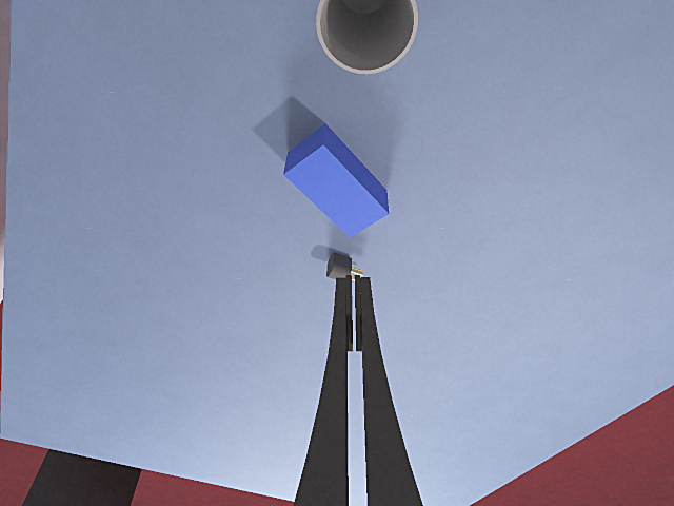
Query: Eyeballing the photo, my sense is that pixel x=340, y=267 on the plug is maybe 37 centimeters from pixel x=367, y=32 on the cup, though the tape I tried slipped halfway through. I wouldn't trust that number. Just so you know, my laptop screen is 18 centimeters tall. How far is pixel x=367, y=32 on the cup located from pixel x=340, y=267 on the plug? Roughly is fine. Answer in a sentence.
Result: It's about 30 centimeters.
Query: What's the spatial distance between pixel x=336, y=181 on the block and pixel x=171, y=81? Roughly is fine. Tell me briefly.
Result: 20 centimeters or so.
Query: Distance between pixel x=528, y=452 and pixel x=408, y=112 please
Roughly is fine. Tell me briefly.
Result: 81 centimeters or so.
